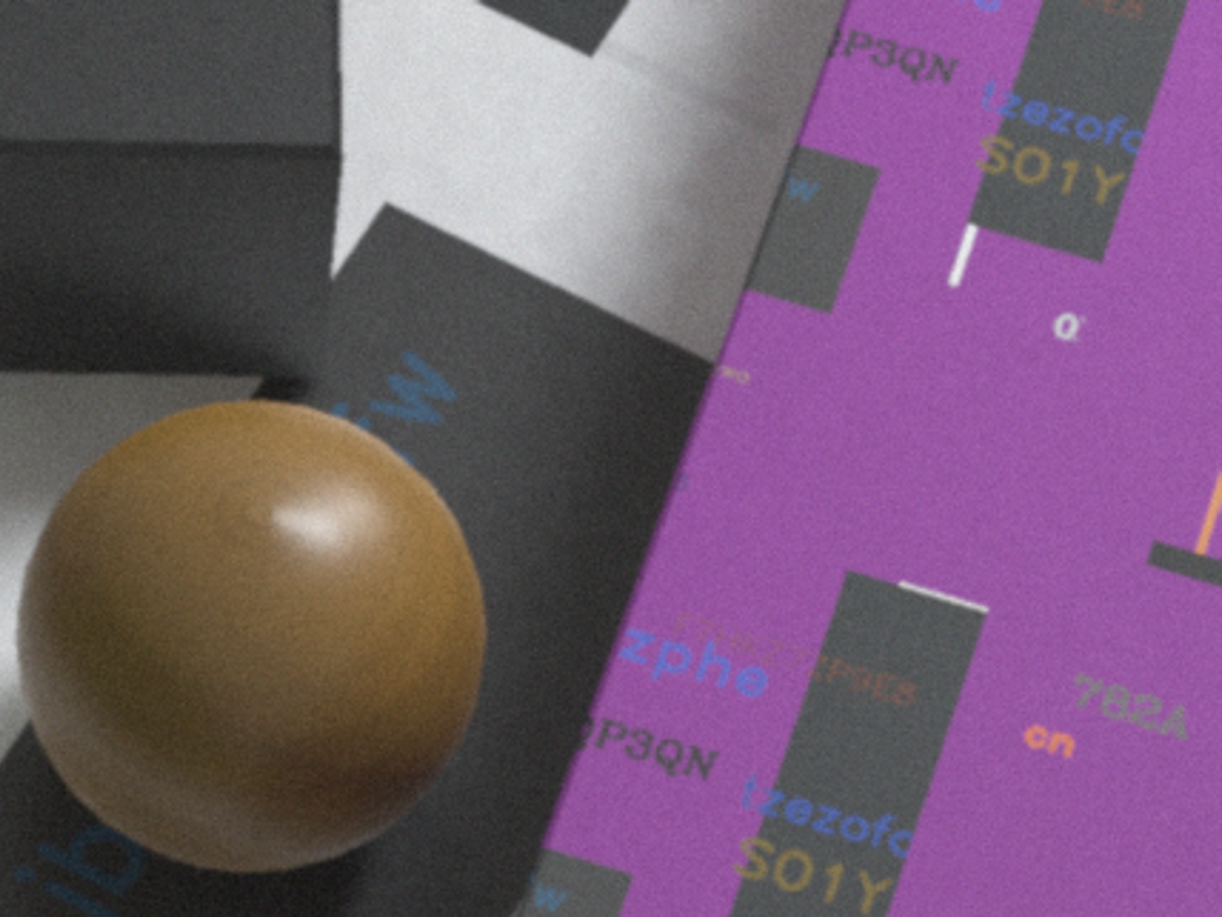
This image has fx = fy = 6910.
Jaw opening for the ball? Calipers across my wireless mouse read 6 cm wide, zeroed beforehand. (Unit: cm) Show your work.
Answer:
Depth ≈ 82.3 cm
Opposite edges: (18, 635), (483, 635)
Size in the image = 483 - 18 = 465 px
Actual size = depth × size in the image / focal length = 82.3 × 465 / 6910 = 5.5 cm
